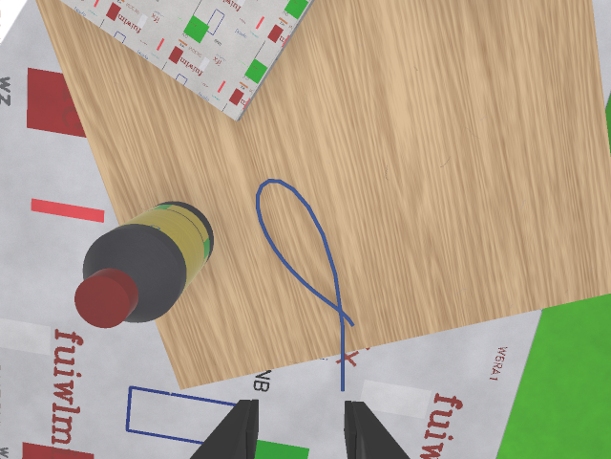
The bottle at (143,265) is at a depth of 27 centimetres.
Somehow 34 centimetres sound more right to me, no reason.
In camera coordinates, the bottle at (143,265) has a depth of 27 centimetres.
